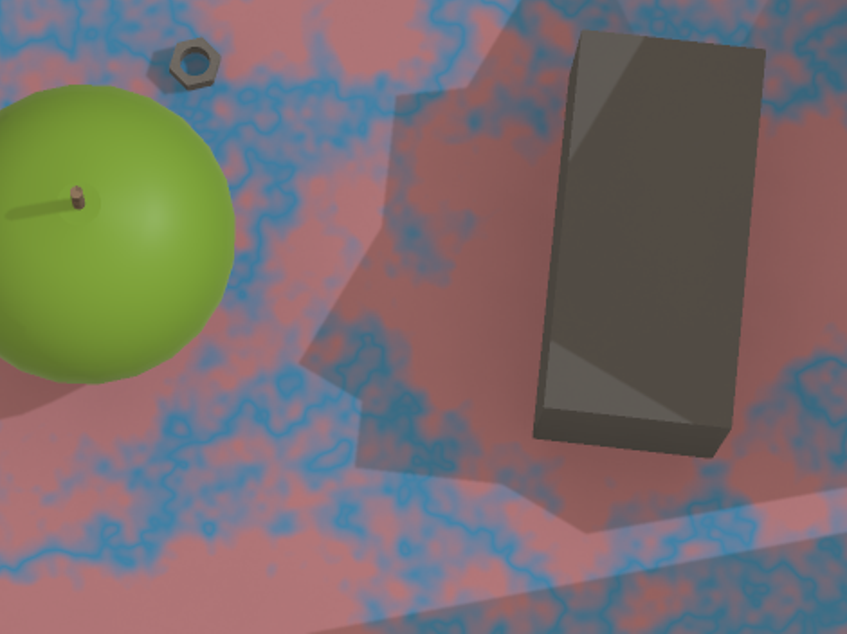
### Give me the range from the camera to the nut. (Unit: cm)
86.4cm

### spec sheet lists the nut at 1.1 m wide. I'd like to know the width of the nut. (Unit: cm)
1.1 m can't be right. It looks like about 1.1cm.

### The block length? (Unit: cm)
8.5cm

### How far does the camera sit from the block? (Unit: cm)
81.8cm

